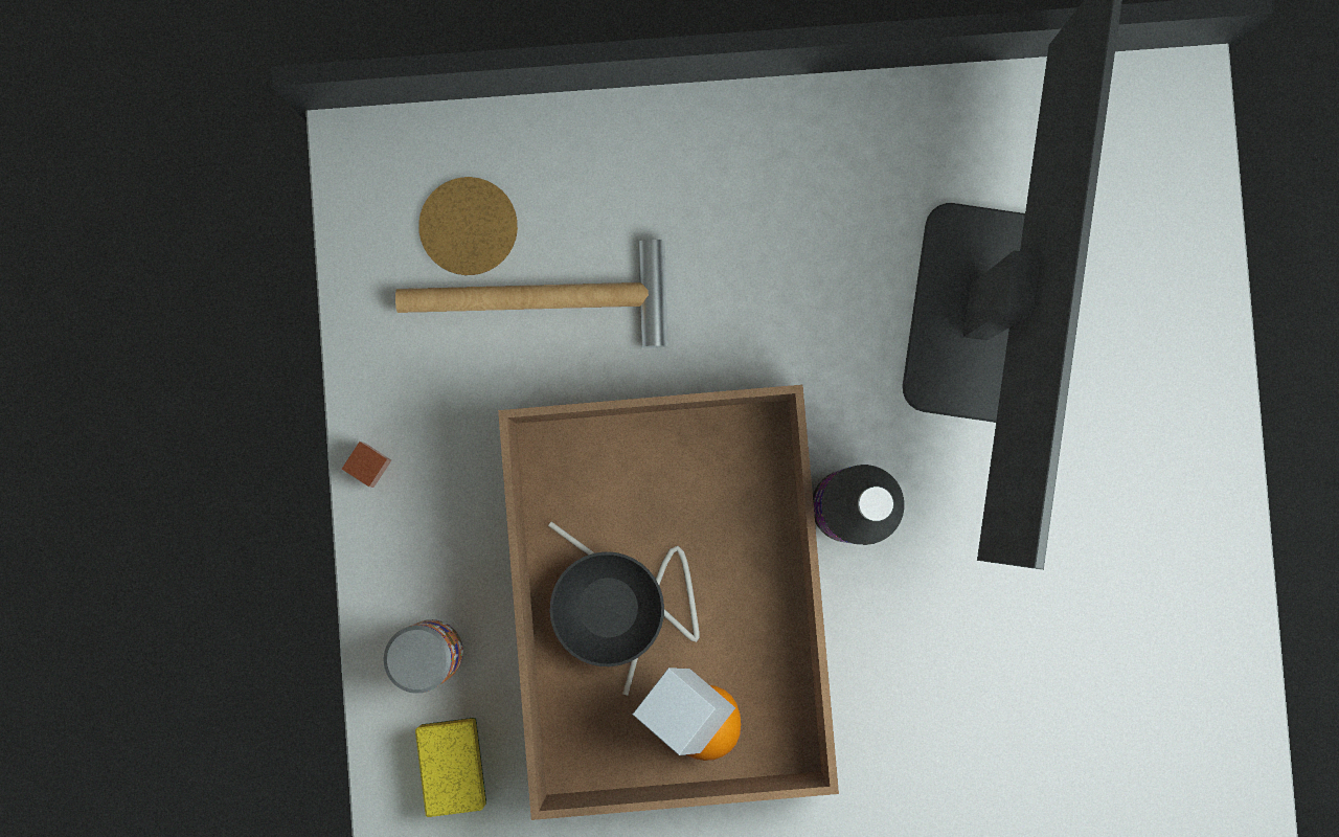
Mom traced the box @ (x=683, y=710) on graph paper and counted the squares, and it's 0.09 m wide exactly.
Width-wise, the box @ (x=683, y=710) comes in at 0.09 m.
